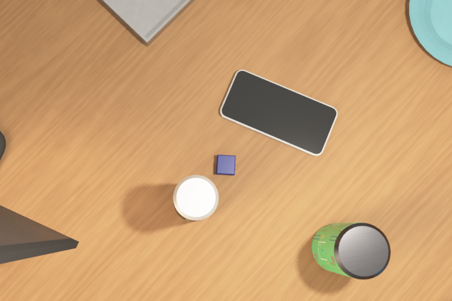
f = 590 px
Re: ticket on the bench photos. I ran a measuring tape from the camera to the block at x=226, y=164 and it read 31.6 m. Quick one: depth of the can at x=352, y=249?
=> Maybe 26.8 inches.
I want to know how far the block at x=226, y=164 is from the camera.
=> It looks closer to 31.6 inches, so I'd double-check that 31.6 m.
